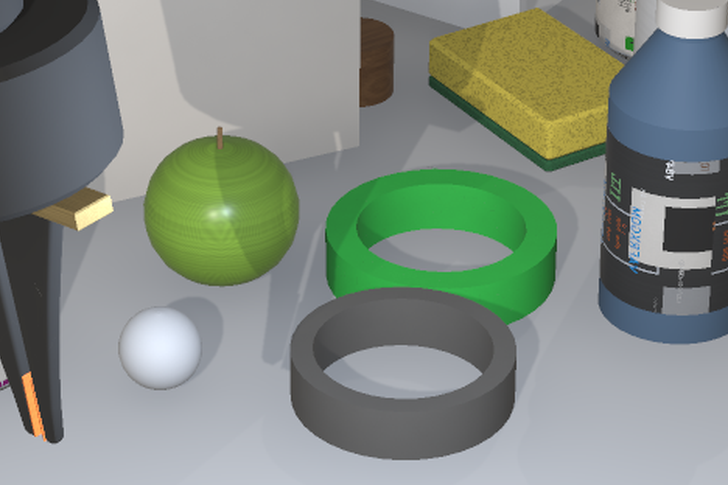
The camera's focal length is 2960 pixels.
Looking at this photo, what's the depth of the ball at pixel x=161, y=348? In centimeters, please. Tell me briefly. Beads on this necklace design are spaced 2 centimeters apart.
It's roughly 124 centimeters from the lens.
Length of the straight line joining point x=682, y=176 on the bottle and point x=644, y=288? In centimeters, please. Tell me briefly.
Around 6 centimeters.
